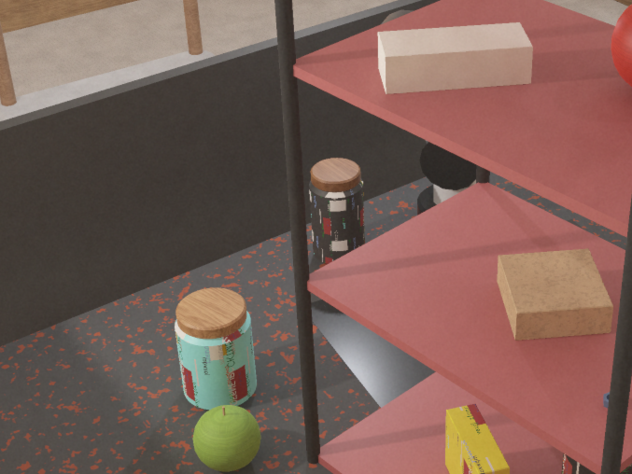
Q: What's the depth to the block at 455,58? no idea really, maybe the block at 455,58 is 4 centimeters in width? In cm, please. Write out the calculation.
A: Physical size ≈ 5.1 cm
Endpoints: (453, 27), (457, 89)
Size in the image = sqrt((457 - 453)^2 + (89 - 27)^2) = 62 px
Focal length ≈ 1240 px
Distance from the camera = focal length * physical size / size in the image = 1240 * 5.1 / 62 = 102.0 cm
